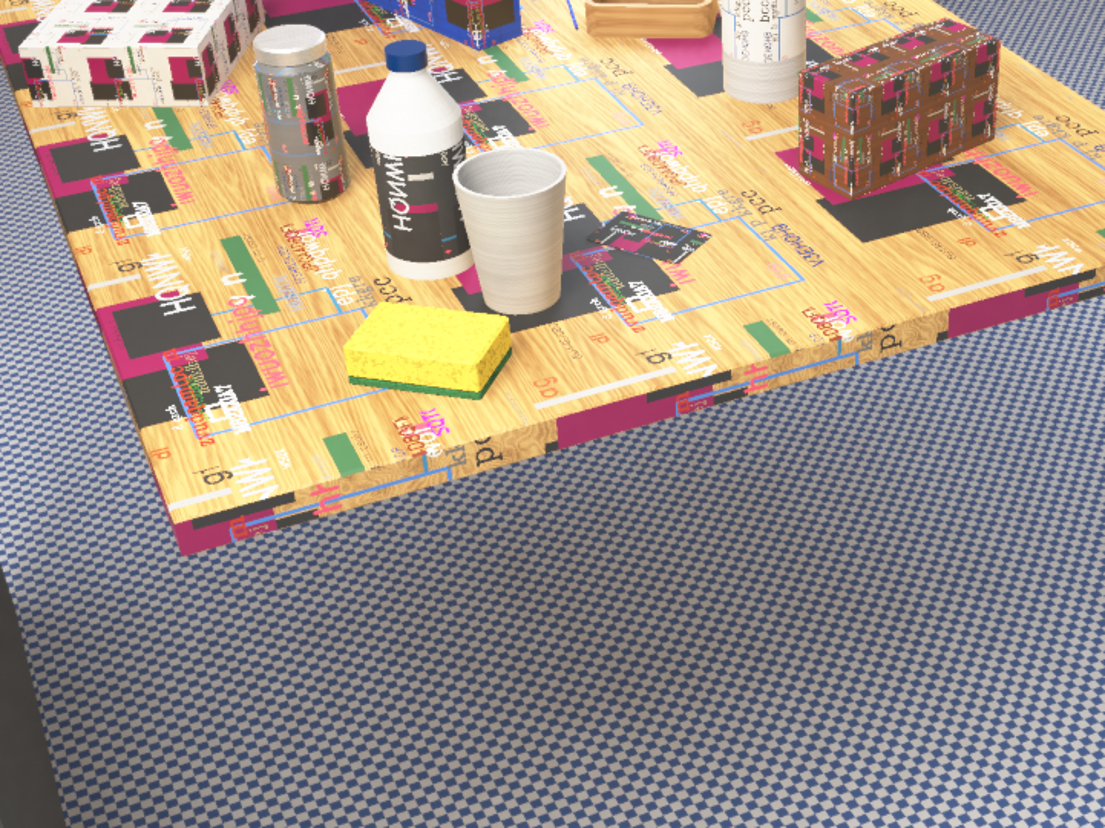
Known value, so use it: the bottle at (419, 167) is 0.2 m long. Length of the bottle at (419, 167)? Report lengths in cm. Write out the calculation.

Real size = 20.0 cm (your figure)
No estimate is needed, so the answer is 20.0 cm.
